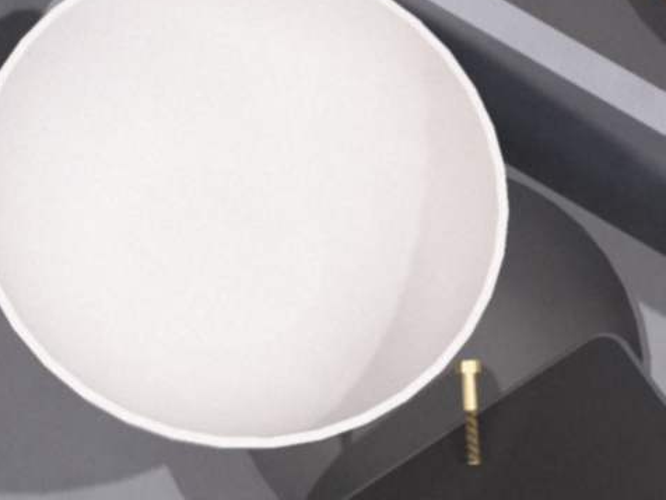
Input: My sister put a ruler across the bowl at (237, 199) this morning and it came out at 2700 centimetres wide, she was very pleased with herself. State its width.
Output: About 18.5 centimetres, going by the photo. Is 2700 centimetres a typo?
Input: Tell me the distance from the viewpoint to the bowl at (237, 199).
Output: Roughly 72.7 centimetres from the viewpoint.
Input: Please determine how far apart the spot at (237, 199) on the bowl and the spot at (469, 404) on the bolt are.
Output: Looks like 11.9 centimetres.
